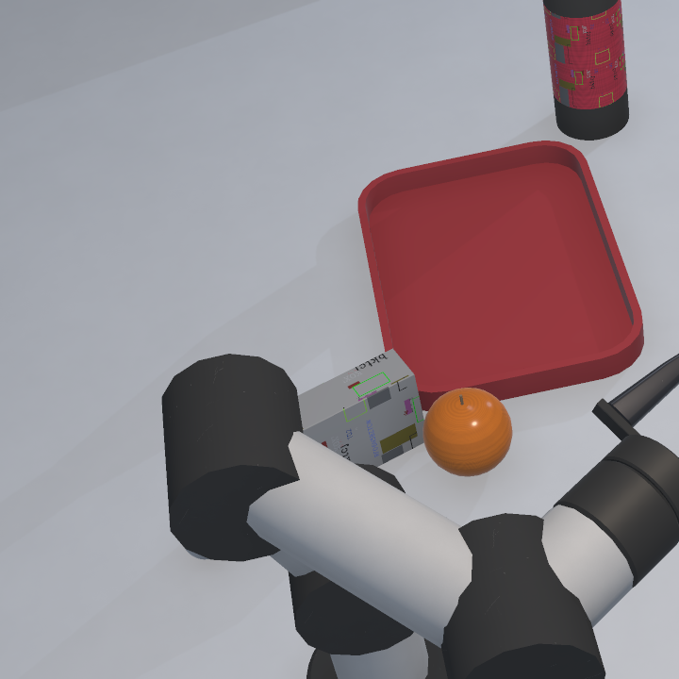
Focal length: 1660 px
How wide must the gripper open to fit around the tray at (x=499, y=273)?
0.23m.
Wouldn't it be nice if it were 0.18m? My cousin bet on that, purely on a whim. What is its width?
0.23m.
